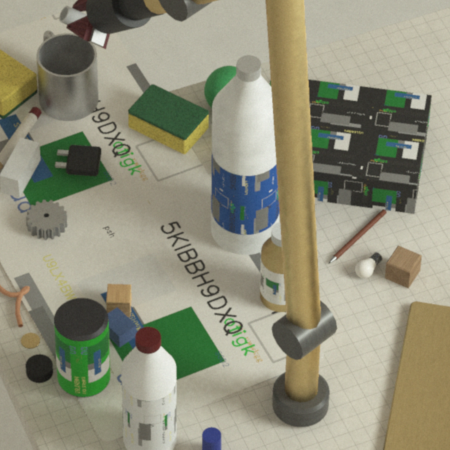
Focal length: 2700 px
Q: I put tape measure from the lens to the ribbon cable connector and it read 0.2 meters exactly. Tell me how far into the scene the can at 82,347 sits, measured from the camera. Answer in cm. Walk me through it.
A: True span ≈ 6.5 cm
Edges: (56, 348), (109, 346)
Apparent span = √((109 − 56)² + (348 − 346)²) = 53 px
Depth = focal length × true span / apparent span = 2700 × 6.5 / 53 = 331.1 cm
